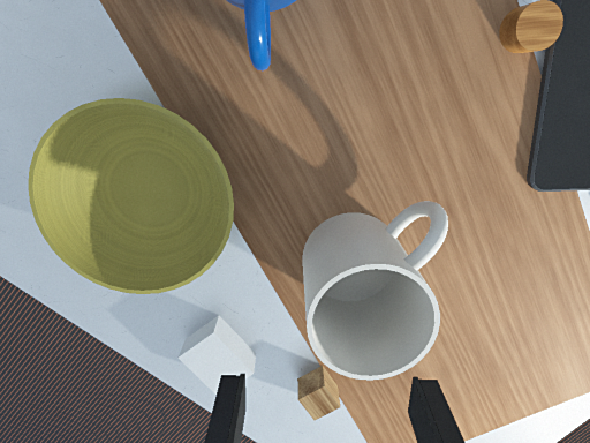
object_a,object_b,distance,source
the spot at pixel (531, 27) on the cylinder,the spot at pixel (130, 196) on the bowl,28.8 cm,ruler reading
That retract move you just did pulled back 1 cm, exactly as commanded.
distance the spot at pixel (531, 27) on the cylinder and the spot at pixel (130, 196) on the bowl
28.8 cm
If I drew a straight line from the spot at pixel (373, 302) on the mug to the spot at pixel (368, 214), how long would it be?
7 cm
